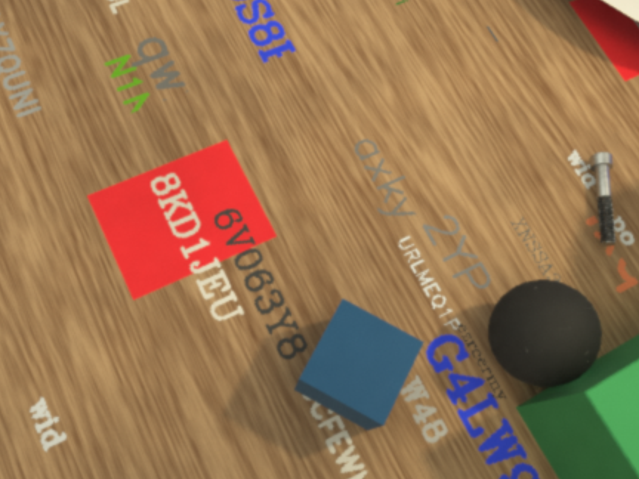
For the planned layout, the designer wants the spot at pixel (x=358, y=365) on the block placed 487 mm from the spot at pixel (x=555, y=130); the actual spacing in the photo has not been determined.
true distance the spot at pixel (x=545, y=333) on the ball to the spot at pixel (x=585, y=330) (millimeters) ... 14
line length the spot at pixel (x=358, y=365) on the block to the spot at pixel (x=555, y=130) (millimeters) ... 152
